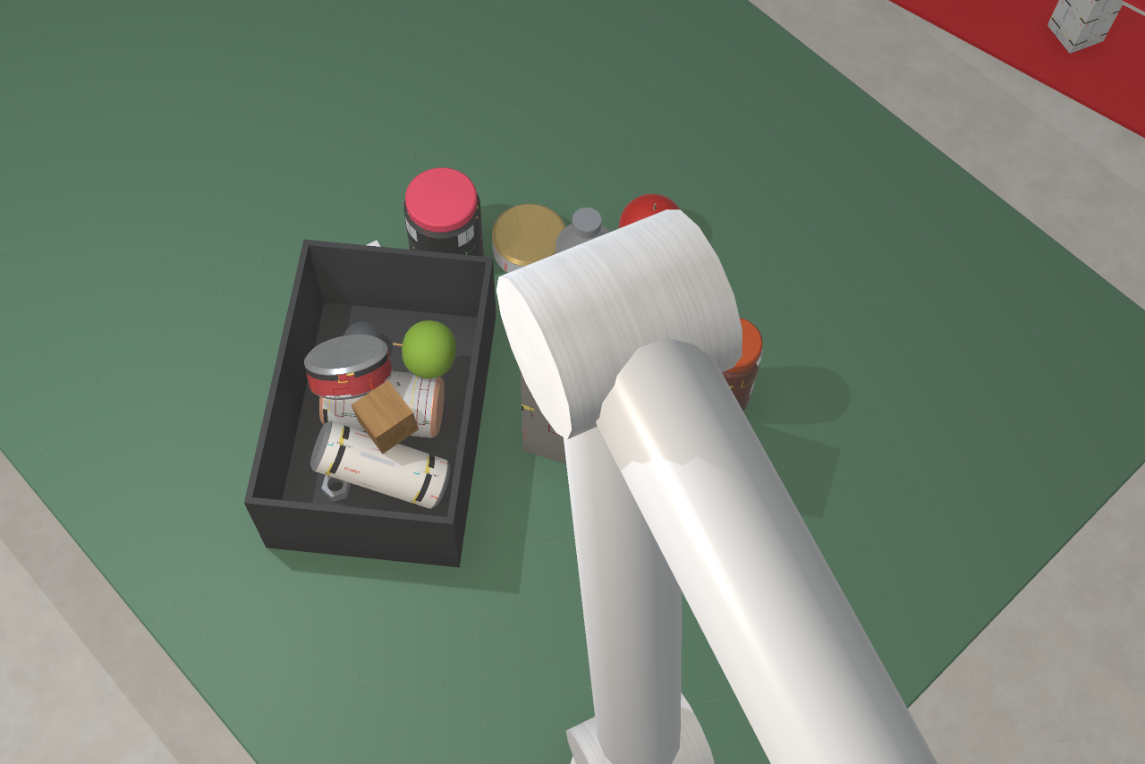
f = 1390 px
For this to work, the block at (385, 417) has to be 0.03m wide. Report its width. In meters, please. In reality, the block at (385, 417) is 0.05m wide.
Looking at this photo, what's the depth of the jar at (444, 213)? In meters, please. The distance between the lens and the jar at (444, 213) is 1.47m.
